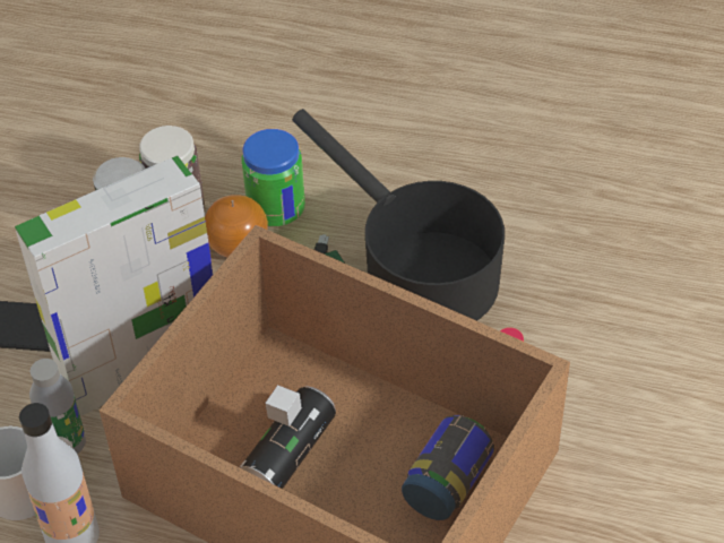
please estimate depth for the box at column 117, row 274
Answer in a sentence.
It's roughly 1.69 m from the lens.
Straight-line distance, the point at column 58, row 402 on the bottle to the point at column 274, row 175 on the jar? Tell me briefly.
About 0.42 m.
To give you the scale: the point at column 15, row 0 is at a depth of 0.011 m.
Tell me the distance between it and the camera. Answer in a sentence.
Roughly 2.31 m. The 0.011 m figure must have the wrong number or unit.
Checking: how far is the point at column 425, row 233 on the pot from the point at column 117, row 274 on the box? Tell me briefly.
About 0.46 m, straight-line.
